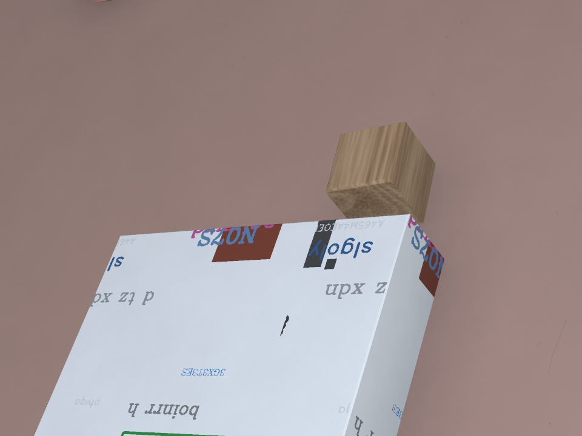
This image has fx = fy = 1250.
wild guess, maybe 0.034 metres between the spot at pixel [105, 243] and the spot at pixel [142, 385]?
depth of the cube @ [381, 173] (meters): 0.598
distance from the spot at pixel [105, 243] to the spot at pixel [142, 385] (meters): 0.167
